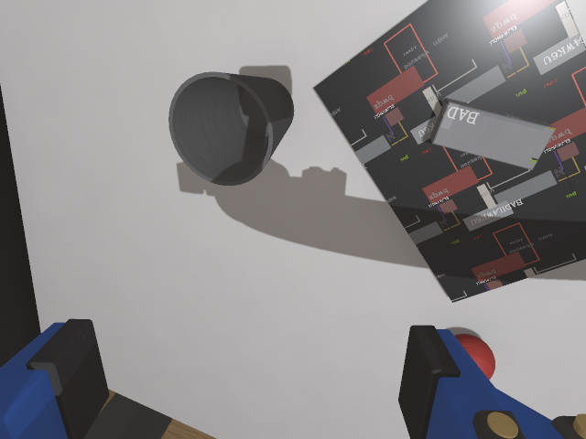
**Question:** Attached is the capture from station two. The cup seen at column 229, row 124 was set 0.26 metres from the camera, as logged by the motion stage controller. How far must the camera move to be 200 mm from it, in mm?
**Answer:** 60 mm

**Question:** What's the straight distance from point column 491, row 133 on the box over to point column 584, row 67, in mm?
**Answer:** 60 mm

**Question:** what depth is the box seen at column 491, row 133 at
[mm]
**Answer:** 210 mm

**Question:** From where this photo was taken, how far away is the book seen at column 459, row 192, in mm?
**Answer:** 249 mm

